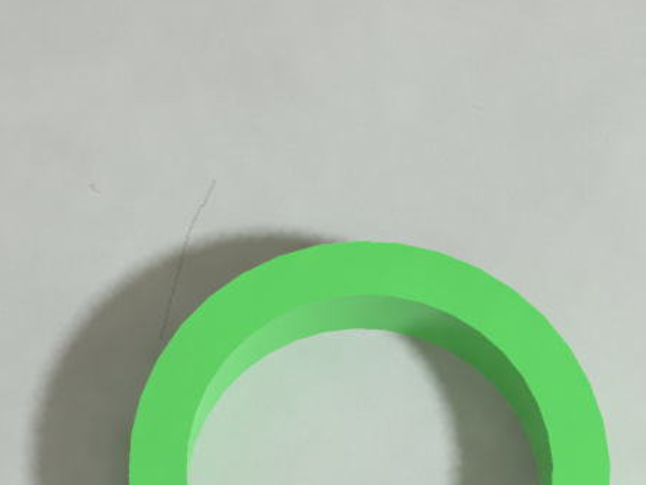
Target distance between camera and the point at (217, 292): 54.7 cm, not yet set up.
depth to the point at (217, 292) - 80.1 cm
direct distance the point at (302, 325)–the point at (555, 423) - 6 cm
